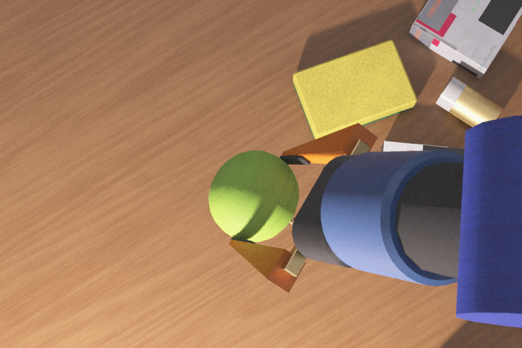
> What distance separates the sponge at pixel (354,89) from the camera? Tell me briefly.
Estimated at 37.5 inches.
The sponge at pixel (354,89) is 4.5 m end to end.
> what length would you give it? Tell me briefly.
I think there's been a mix-up: it looks like 4.5 inches, not 4.5 m.
